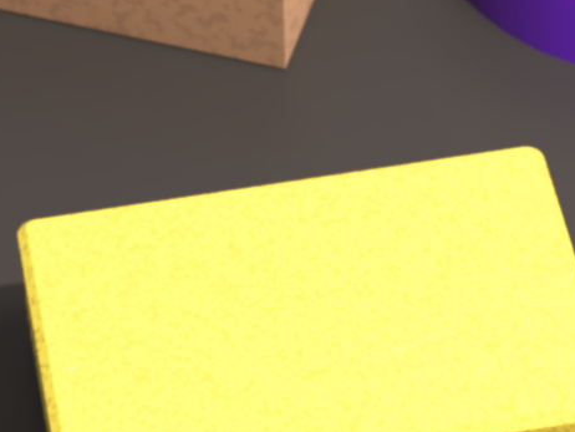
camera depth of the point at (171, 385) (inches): 25
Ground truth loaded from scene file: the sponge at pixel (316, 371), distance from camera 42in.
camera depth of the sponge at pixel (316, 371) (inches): 42
